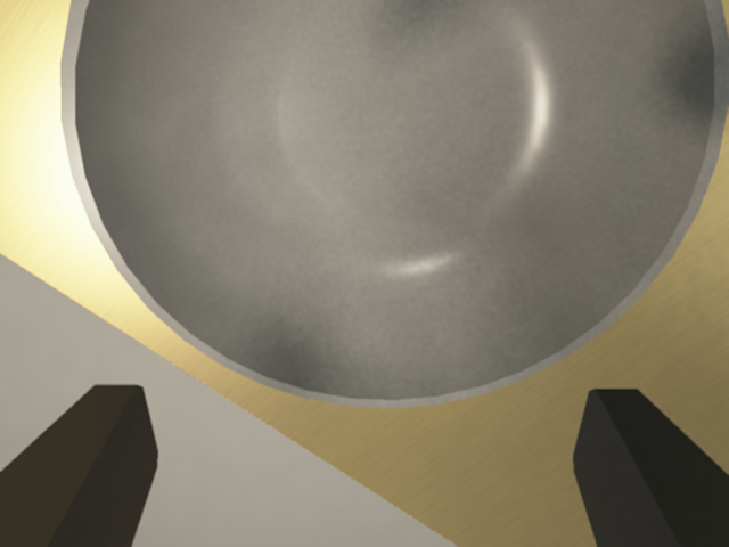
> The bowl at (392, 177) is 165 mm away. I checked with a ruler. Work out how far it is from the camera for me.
165 mm
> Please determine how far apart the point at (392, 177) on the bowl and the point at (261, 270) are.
43 mm
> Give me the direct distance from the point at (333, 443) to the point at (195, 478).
994 mm
